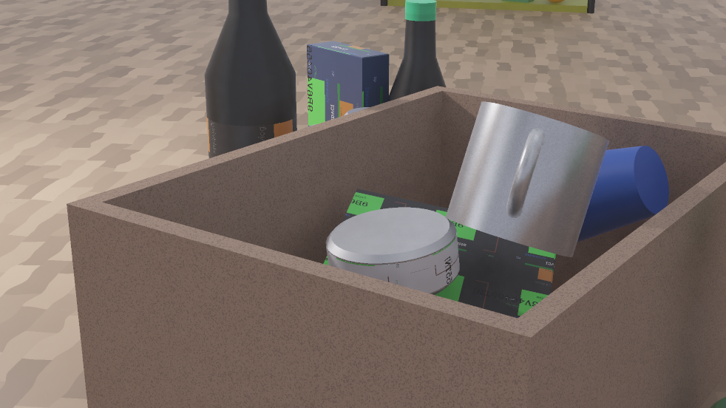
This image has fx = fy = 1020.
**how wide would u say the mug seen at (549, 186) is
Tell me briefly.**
0.085 meters, roughly.

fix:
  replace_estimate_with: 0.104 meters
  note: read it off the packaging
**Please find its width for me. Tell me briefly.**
I'll go with the given 0.104 meters.

